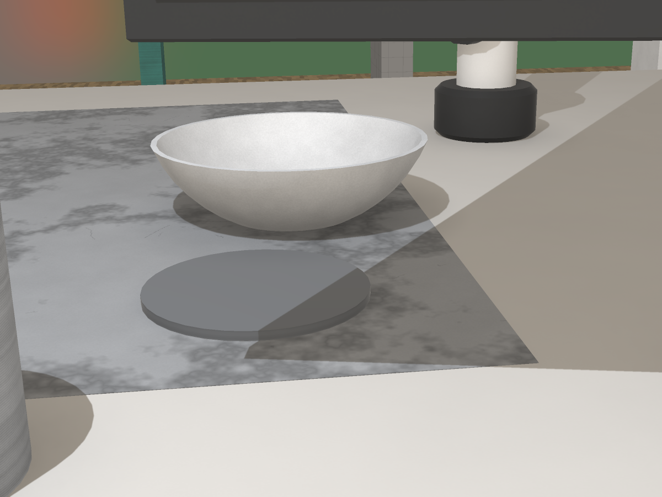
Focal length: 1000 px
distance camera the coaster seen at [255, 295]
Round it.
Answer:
16 inches
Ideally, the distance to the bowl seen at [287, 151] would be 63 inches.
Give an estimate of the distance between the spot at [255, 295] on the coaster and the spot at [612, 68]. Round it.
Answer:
196 inches
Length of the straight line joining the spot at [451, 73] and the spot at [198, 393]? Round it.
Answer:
190 inches
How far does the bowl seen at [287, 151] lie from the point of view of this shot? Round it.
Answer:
23 inches
